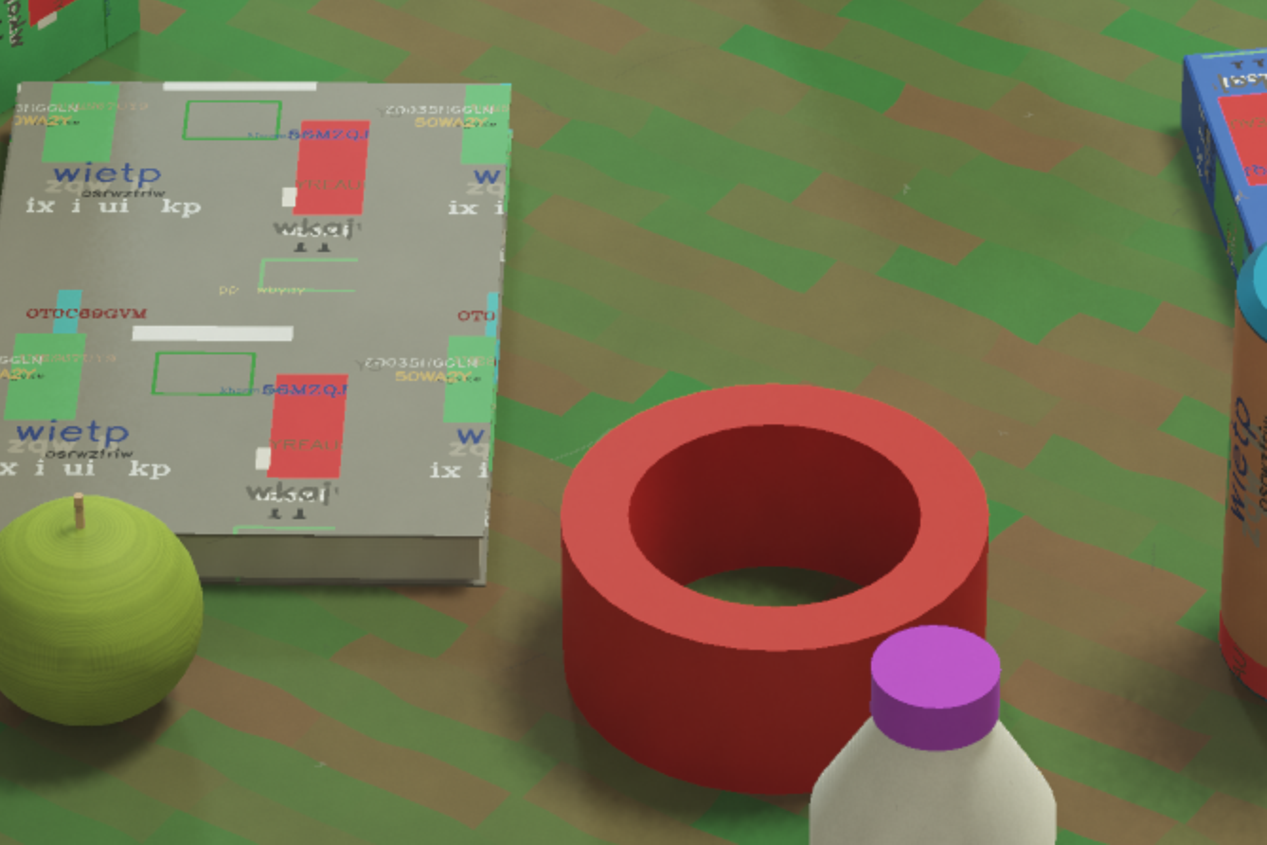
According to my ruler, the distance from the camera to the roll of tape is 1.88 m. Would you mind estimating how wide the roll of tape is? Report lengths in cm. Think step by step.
Distance from the camera ≈ 188.0 cm (given)
Edges: (563, 590), (985, 590)
Size in the image = 985 - 563 = 422 px
Focal length ≈ 7300 px
Actual size = distance from the camera × size in the image / focal length = 188.0 × 422 / 7300 = 10.9 cm
